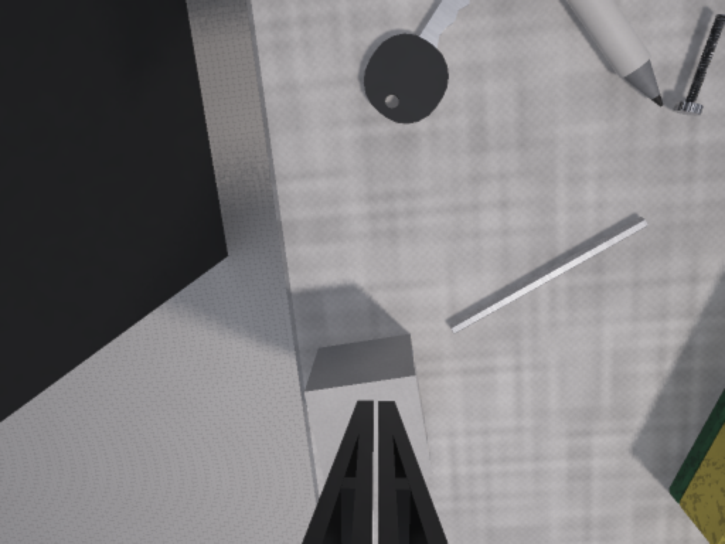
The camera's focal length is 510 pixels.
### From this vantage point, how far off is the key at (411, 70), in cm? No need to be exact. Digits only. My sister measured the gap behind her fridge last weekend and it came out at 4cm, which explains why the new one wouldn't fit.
15

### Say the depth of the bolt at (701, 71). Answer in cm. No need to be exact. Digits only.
14

